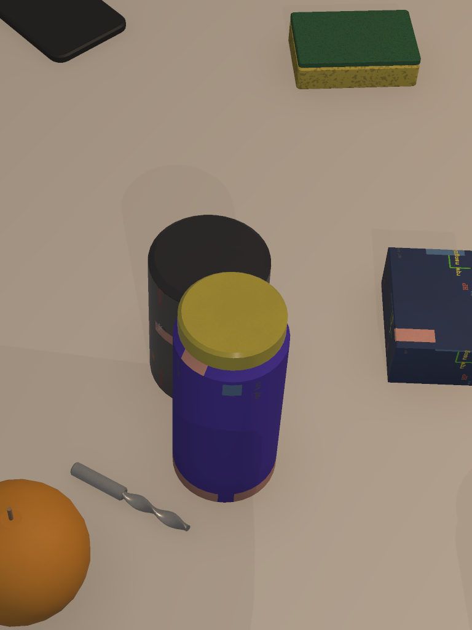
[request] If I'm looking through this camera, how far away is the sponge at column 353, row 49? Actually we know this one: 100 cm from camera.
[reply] 100 cm
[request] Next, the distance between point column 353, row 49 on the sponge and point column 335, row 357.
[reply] approx. 28 cm
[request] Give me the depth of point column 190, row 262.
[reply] approx. 75.2 cm
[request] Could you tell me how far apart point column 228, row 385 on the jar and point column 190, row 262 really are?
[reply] approx. 10.4 cm
